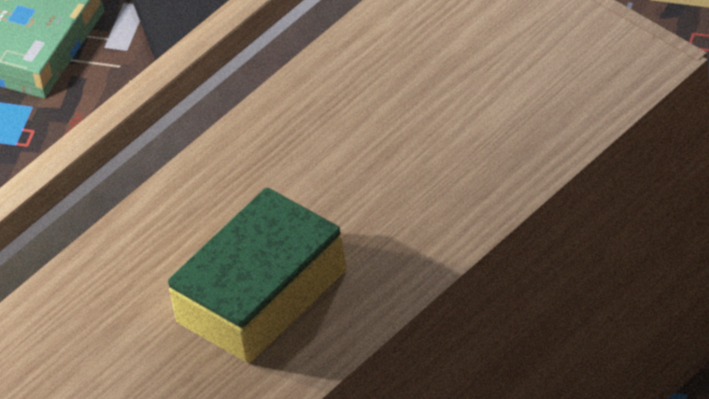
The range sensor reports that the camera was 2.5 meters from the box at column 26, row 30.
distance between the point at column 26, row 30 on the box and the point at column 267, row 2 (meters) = 0.27
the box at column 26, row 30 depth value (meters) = 2.5
